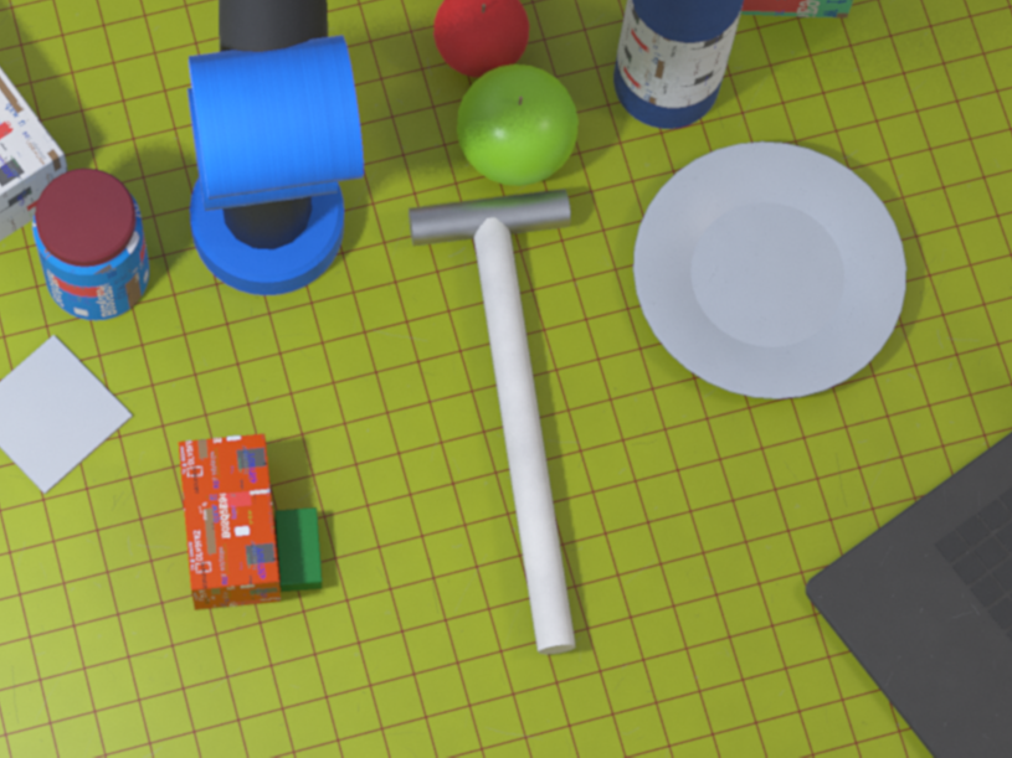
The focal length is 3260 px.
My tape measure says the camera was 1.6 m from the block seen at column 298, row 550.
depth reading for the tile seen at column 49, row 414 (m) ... 1.63
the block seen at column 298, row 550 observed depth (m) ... 1.6
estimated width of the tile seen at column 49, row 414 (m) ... 0.06
